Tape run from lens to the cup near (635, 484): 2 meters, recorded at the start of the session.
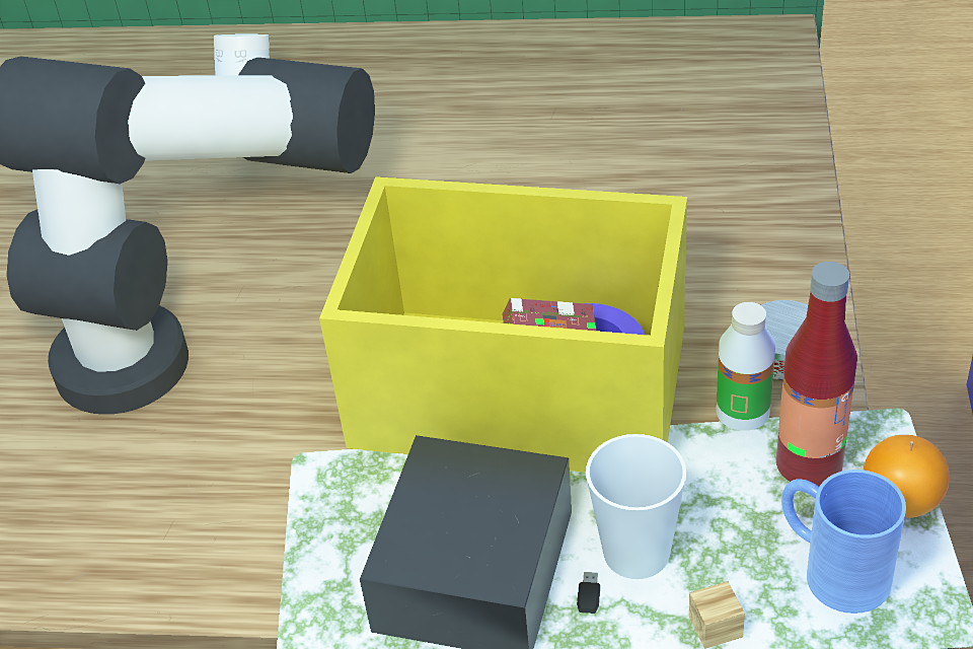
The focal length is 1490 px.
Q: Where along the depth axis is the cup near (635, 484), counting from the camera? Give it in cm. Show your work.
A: Depth ≈ 200.0 cm (given)
No estimate is needed, so the answer is 200.0 cm.
